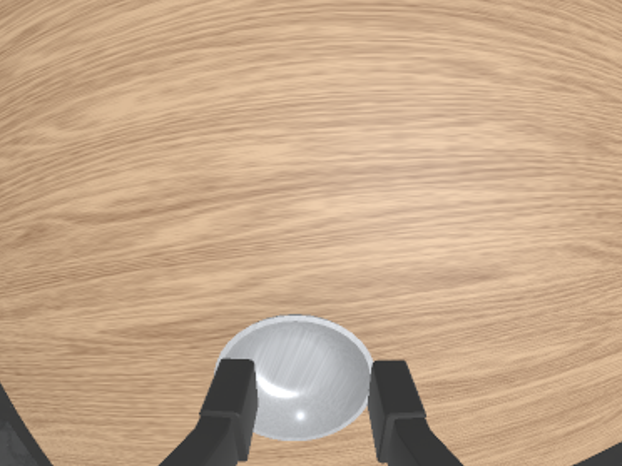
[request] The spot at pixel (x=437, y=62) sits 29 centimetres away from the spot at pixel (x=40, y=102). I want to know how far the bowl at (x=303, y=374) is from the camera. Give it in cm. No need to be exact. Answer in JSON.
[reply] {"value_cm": 27}
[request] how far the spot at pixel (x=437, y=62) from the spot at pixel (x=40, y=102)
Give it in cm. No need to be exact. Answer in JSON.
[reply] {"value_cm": 29}
